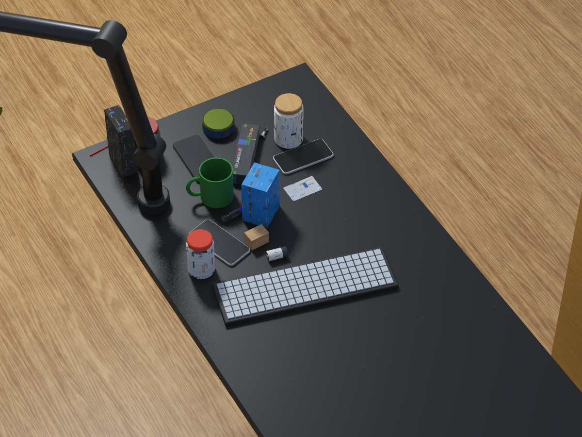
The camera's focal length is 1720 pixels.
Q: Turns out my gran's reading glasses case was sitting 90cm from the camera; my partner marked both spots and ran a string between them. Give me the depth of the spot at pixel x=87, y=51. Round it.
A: 610cm
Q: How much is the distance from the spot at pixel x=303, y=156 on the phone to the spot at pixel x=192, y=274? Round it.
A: 49cm
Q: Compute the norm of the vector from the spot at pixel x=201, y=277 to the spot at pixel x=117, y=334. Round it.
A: 111cm
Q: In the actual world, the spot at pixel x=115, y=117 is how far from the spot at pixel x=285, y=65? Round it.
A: 177cm
